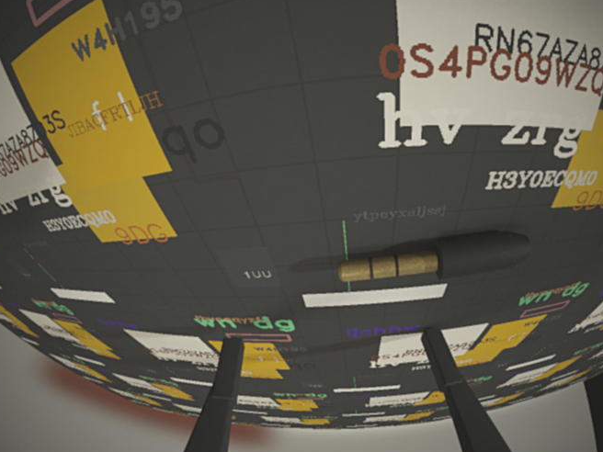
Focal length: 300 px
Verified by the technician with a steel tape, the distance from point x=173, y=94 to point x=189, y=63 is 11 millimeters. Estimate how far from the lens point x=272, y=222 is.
111 millimeters
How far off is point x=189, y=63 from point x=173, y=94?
11 millimeters
